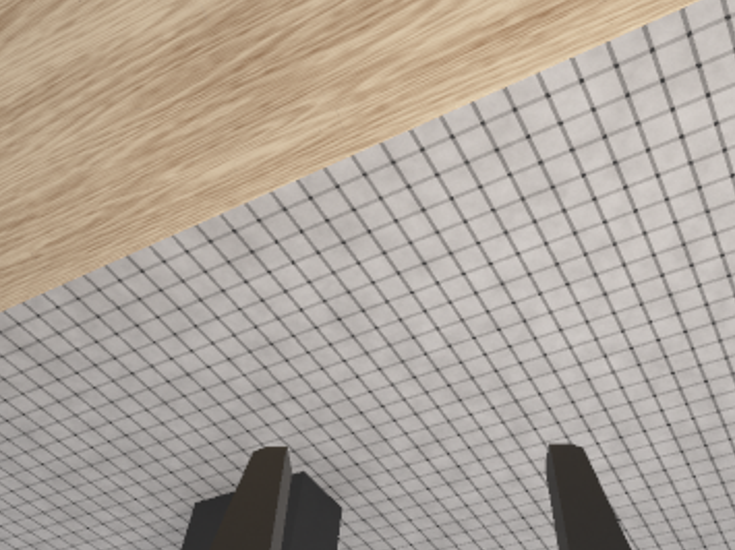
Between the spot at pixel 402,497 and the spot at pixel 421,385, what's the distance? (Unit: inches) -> roughly 17 inches
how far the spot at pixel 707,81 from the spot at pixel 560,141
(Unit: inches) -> roughly 9 inches
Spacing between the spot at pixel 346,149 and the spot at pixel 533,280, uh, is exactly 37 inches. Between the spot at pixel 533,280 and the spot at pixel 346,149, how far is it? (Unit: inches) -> 37 inches
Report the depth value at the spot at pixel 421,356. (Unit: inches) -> roughly 54 inches
